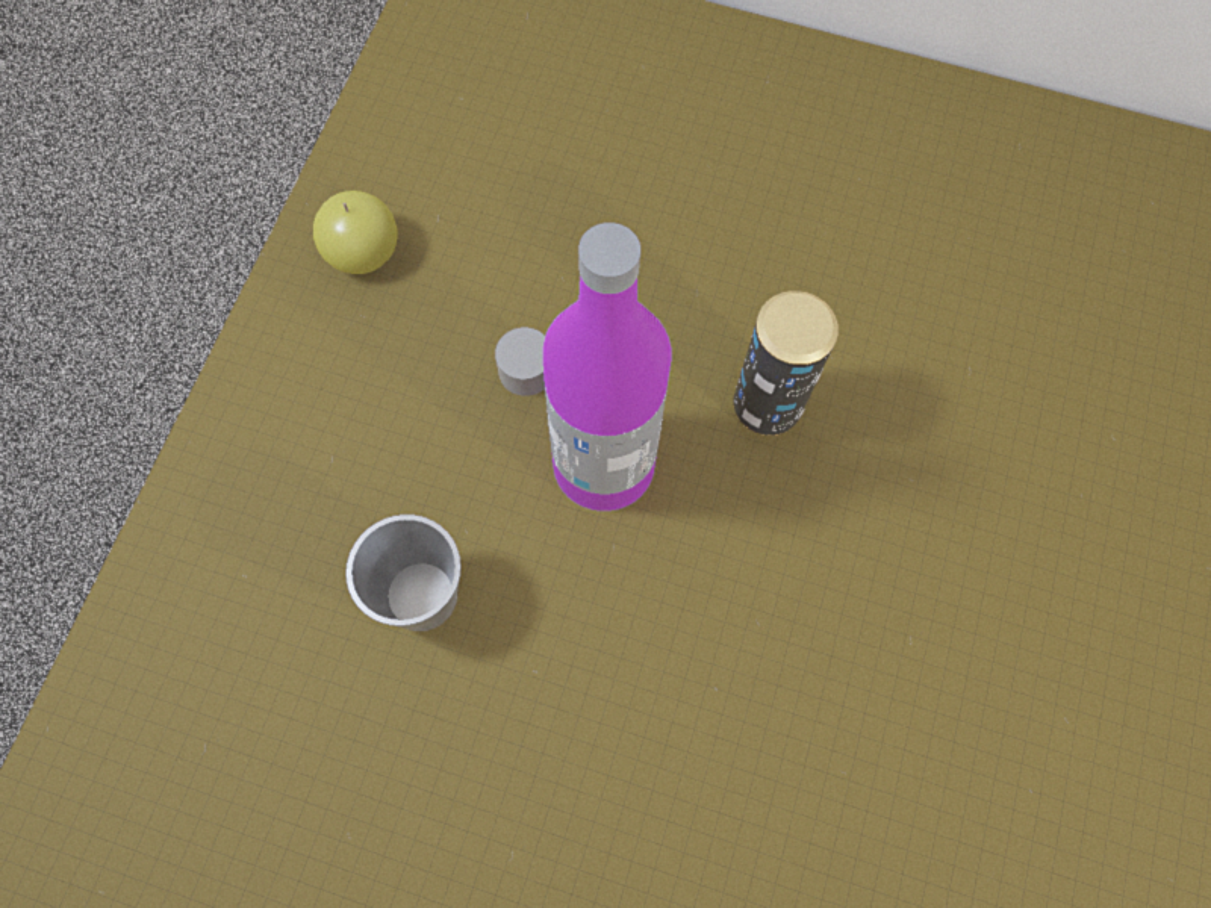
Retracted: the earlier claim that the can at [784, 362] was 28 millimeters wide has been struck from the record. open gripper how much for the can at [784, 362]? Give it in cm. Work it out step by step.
Distance from the camera ≈ 71.2 cm
Endpoints: (749, 348), (818, 378)
Span in the image = √((818 - 749)² + (378 - 348)²) = 75 px
Focal length ≈ 1070 px
True span = distance from the camera · span in the image / focal length = 71.2 · 75 / 1070 = 5.0 cm
